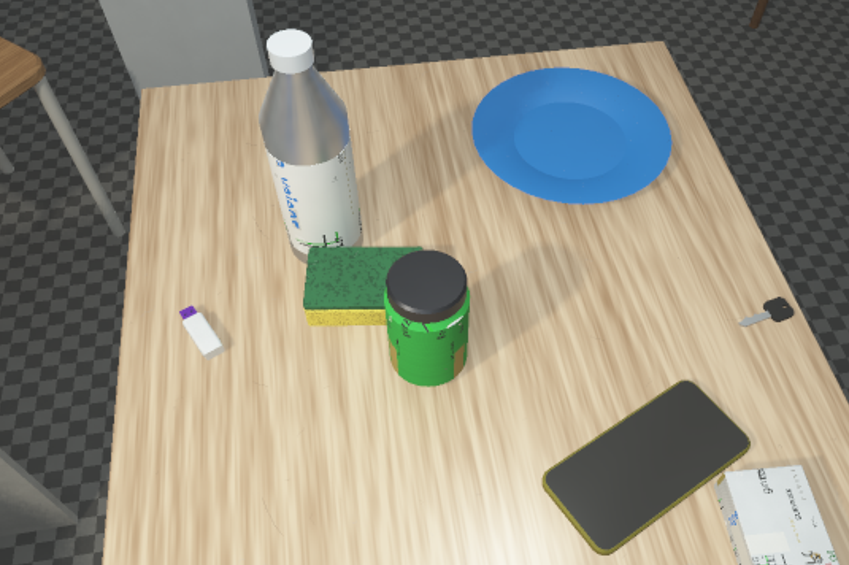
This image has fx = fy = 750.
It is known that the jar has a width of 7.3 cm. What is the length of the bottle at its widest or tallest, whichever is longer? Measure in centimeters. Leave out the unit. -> 22.2
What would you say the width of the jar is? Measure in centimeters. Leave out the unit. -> 7.3
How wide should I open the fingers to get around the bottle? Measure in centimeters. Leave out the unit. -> 7.9
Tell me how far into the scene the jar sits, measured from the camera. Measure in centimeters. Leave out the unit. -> 64.5
